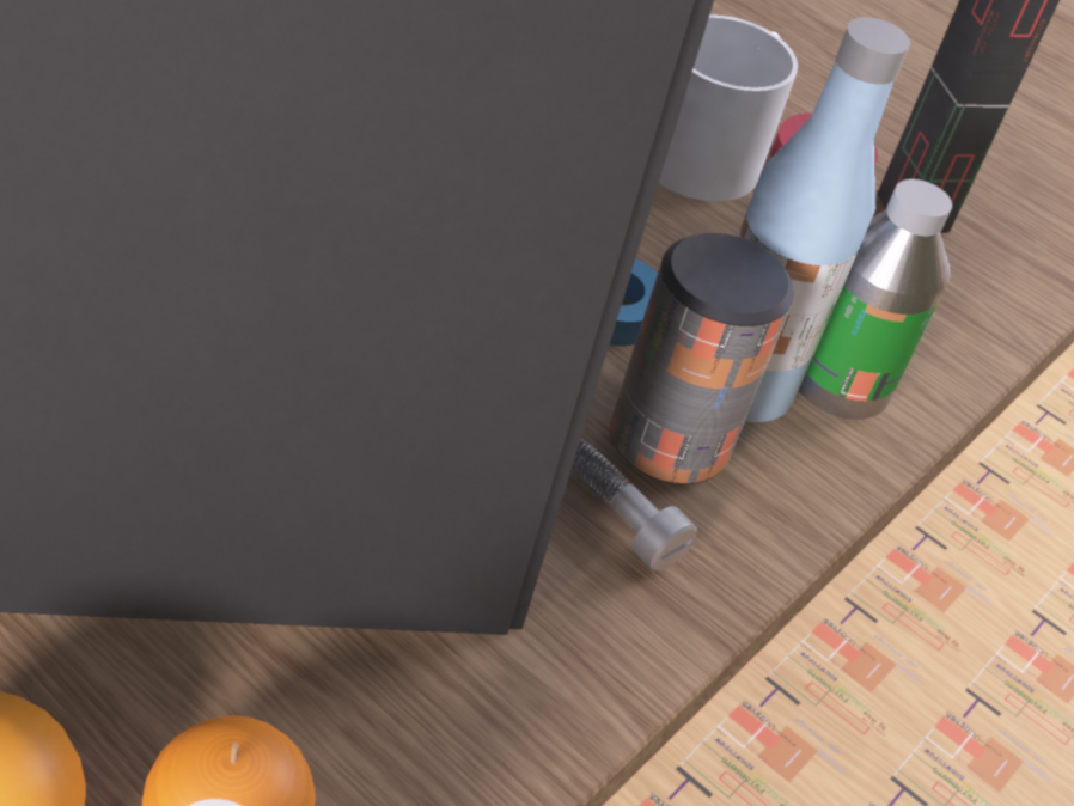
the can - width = 6 cm
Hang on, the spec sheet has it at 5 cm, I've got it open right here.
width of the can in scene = 5 cm
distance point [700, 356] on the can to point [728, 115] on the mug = 20 cm
